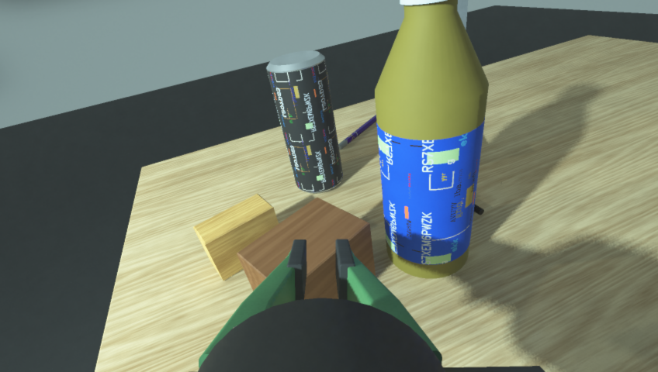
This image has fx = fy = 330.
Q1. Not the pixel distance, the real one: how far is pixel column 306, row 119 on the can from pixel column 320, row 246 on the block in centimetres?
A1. 13.6 cm

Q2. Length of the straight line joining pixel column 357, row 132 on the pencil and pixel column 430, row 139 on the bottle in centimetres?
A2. 26.8 cm

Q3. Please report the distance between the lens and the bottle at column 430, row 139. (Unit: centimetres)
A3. 17.5 cm

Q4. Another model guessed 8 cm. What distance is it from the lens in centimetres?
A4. 17.5 cm

